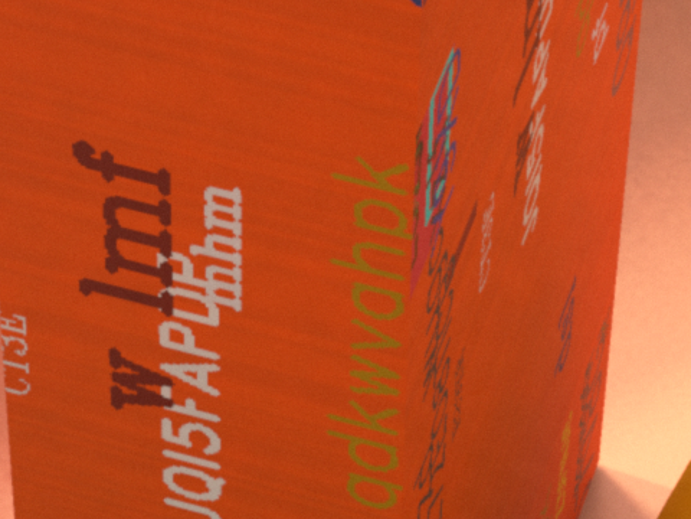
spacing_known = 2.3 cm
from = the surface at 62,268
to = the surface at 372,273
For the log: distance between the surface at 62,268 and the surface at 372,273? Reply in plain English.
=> It comes to 2.3 cm.
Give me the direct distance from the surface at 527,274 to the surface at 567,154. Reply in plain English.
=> I get 1.1 cm.
